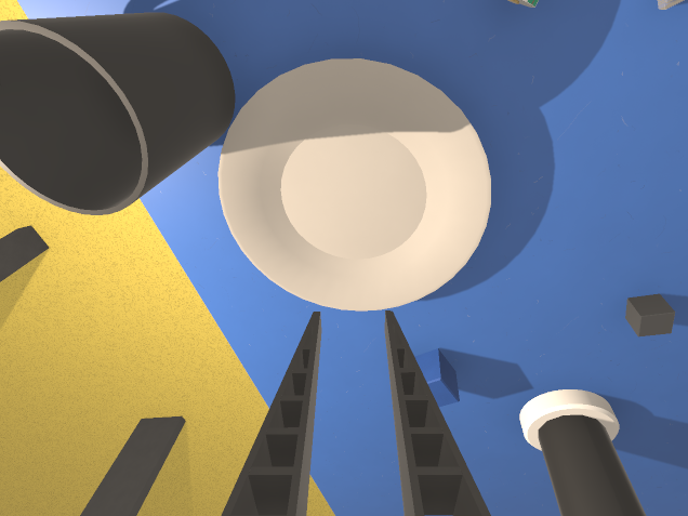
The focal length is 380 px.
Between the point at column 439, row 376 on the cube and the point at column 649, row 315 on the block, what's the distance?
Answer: 0.172 metres.
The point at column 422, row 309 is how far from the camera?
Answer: 0.353 metres.
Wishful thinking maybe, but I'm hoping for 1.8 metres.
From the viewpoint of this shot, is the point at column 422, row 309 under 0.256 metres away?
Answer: Nope.
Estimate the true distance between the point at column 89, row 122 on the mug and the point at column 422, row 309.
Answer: 0.292 metres.
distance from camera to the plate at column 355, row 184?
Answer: 0.287 metres.
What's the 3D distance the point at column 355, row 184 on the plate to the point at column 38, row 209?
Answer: 1.724 metres.
